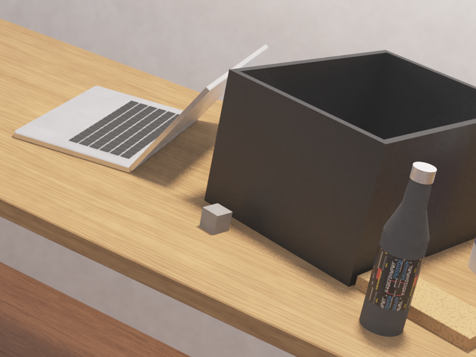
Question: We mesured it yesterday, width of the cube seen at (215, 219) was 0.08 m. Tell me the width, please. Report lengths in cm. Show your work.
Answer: Actual size = 8.0 cm (your figure)
Answer: 8.0 cm
